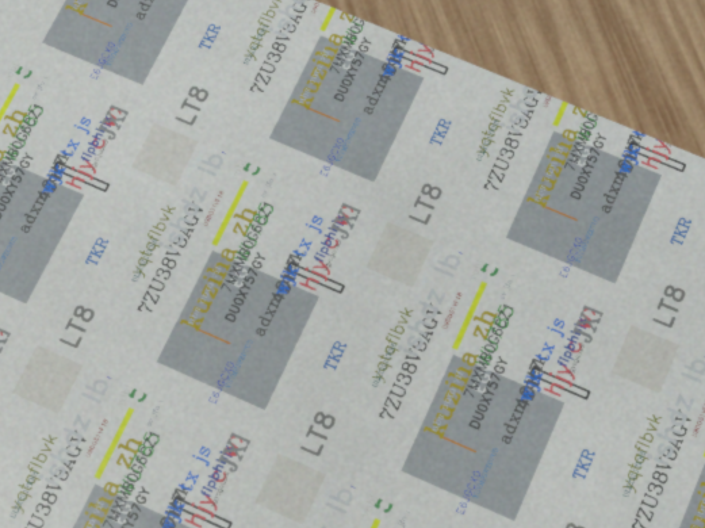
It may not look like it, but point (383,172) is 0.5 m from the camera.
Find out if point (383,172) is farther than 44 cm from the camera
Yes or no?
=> Yes.
